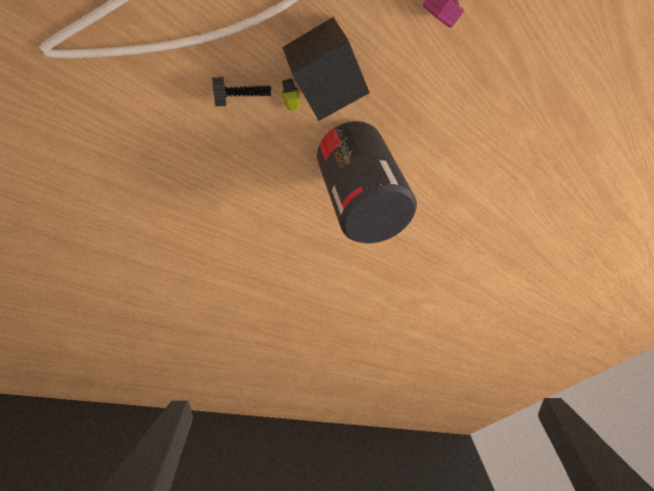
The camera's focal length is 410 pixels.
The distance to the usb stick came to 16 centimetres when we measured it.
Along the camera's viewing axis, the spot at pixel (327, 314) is 69 centimetres out.
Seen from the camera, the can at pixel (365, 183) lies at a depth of 35 centimetres.
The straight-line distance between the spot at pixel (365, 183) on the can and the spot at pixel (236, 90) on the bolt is 14 centimetres.
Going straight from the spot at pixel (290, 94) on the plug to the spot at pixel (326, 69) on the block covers 6 centimetres.
